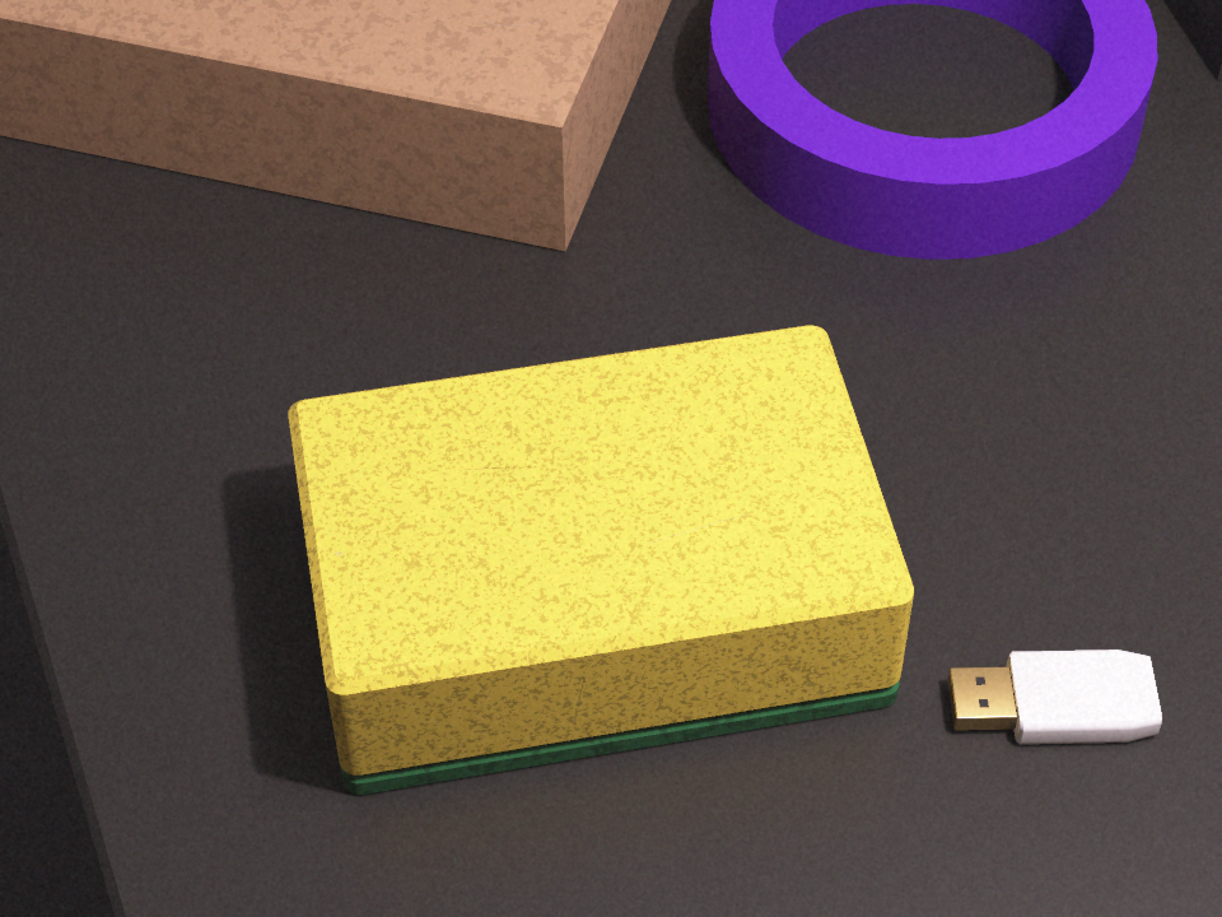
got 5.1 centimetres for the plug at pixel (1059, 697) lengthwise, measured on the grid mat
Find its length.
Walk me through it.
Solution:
Actual size ≈ 5.1 cm, as given
So the length is 5.1 cm.
